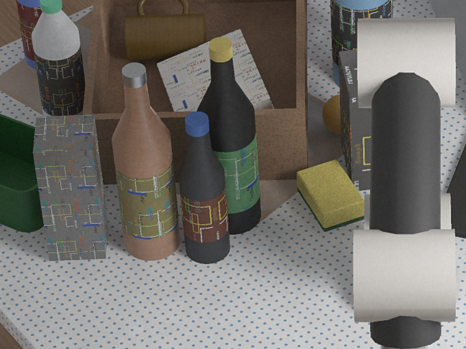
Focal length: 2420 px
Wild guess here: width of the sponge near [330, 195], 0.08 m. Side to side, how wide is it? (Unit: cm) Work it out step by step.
Distance from the camera ≈ 327.4 cm
Endpoints: (309, 209), (351, 182)
Apparent size = √((351 − 309)² + (209 − 182)²) = 50 px
Actual size = distance from the camera × apparent size / focal length = 327.4 × 50 / 2420 = 6.8 cm
